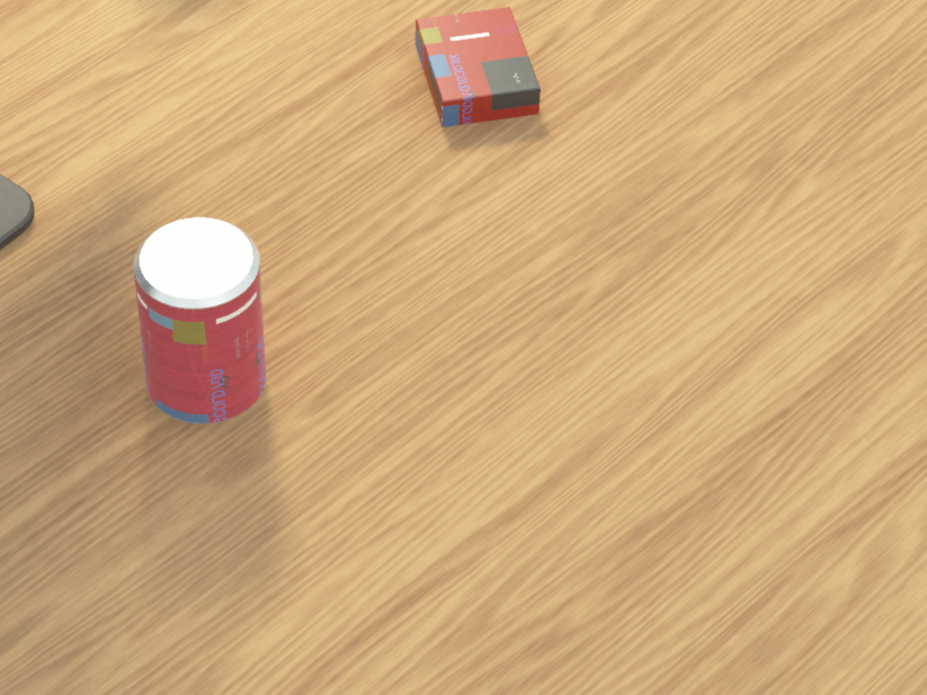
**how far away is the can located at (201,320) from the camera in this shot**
About 1.37m.

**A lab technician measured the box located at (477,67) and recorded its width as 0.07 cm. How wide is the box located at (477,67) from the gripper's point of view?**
I think there's been a mix-up: it looks like 0.07m, not 0.07 cm.

